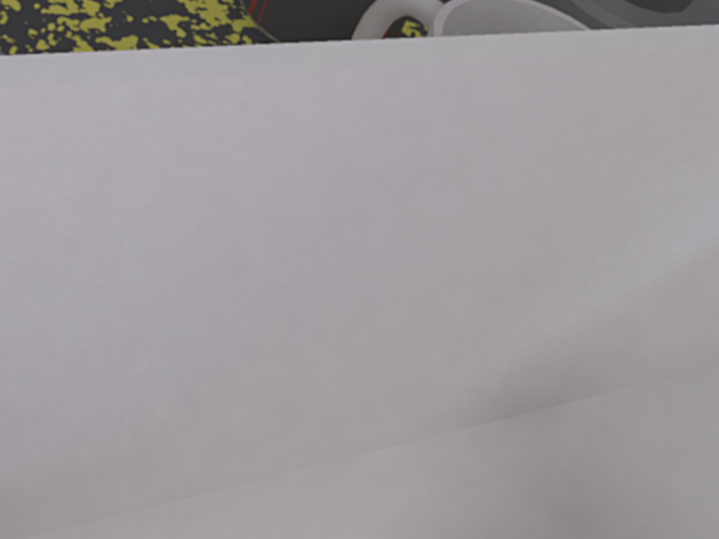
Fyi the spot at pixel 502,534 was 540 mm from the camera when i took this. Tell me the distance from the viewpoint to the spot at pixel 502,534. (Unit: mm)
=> 540 mm.
